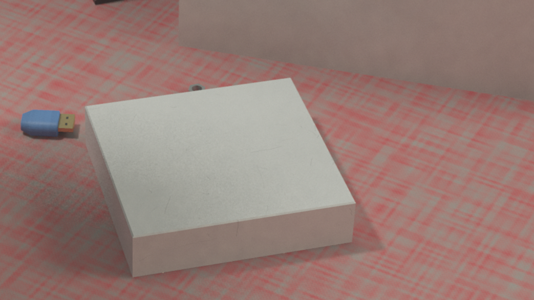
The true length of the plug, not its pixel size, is 3.1 cm.
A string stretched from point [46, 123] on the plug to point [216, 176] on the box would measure 12.4 cm.
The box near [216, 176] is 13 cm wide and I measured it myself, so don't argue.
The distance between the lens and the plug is 107 cm.
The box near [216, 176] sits 100.2 cm from the camera.
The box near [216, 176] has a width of 13 cm.
